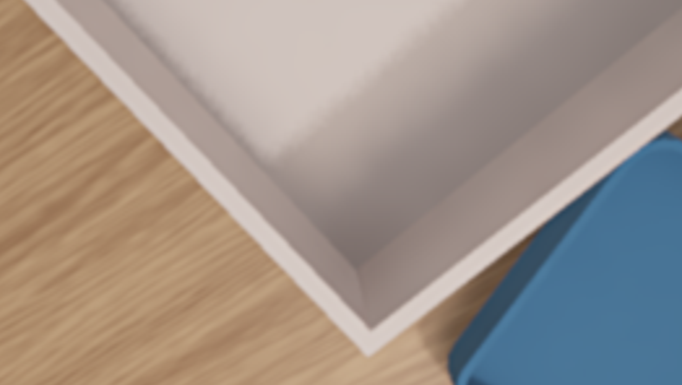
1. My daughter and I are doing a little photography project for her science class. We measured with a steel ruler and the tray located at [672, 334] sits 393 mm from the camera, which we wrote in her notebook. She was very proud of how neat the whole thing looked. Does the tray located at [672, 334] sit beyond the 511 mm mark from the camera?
no
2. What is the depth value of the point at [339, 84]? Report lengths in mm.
353 mm
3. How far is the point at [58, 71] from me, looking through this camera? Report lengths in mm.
346 mm
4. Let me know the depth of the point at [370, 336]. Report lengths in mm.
326 mm
